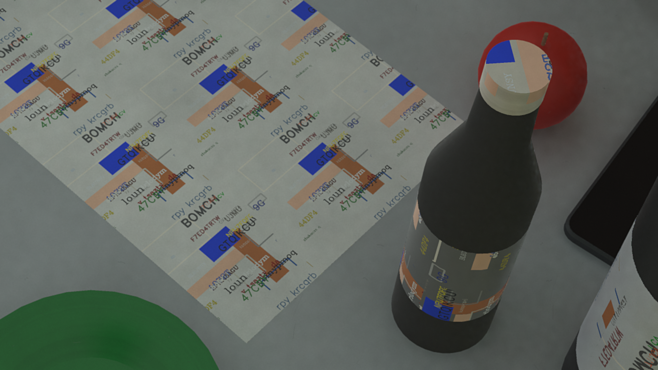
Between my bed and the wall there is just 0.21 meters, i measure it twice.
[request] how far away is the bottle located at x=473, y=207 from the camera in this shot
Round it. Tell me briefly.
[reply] Around 0.68 meters.
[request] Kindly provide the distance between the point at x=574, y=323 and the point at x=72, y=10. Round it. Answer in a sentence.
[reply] I get 0.38 meters.
